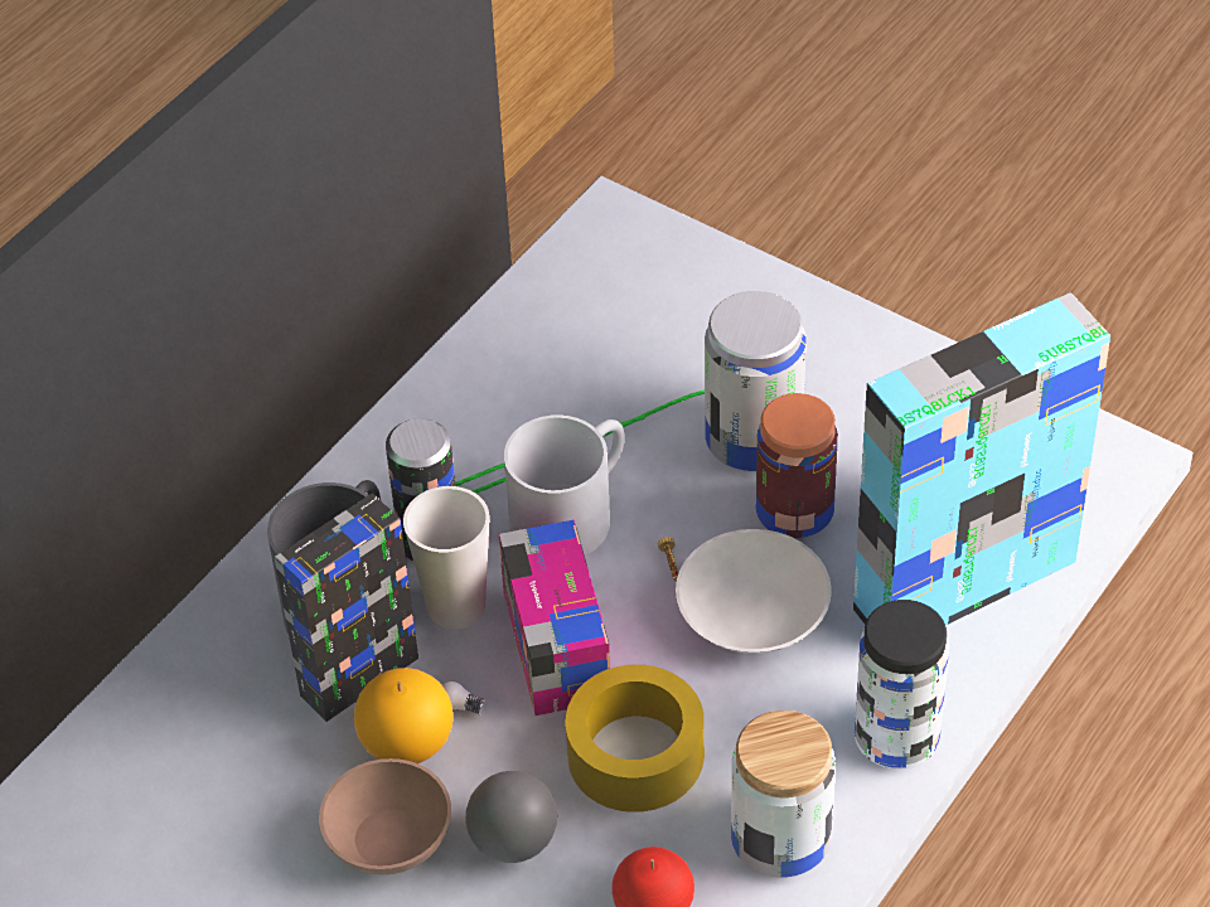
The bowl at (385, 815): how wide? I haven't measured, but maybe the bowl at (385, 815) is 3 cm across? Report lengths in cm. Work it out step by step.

Depth ≈ 223.6 cm
Endpoints: (342, 859), (430, 771)
Apparent size = √((430 − 342)² + (859 − 771)²) = 124 px
Focal length ≈ 2870 px
Real size = depth × apparent size ÷ focal length = 223.6 × 124 ÷ 2870 = 9.7 cm
